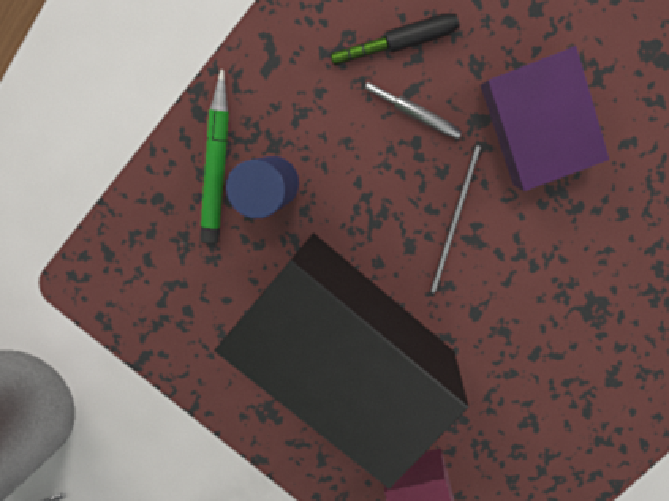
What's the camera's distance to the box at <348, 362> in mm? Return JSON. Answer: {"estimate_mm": 276}
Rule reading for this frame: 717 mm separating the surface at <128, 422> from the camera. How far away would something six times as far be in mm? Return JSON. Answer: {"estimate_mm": 4302}
